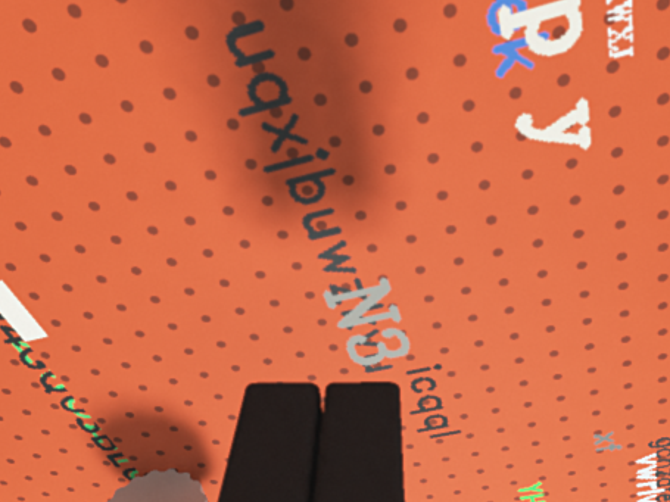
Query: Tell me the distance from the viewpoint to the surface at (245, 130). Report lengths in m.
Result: about 0.104 m
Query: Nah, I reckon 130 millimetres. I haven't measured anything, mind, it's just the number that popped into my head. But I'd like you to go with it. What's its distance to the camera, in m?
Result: about 0.104 m
